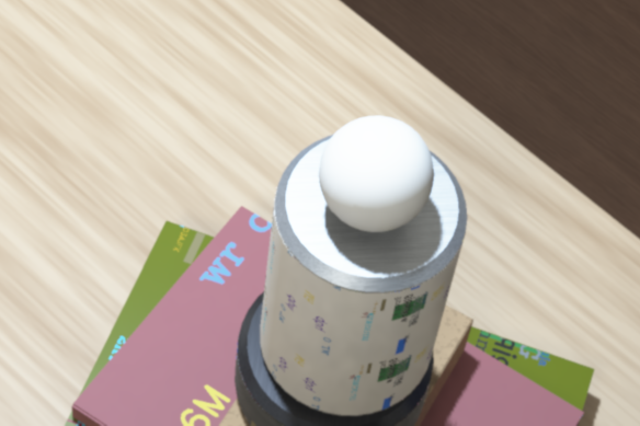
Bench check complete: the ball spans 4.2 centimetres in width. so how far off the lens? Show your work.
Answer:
Real size = 4.2 cm (from the question)
Edge pixels: (324, 200), (428, 148)
Size in pixels = sqrt((428 - 324)^2 + (200 - 148)^2) = 116 px
Focal length: about 1800 px
Distance from the camera = focal length * real size / size in pixels = 1800 * 4.2 / 116 = 65.2 cm
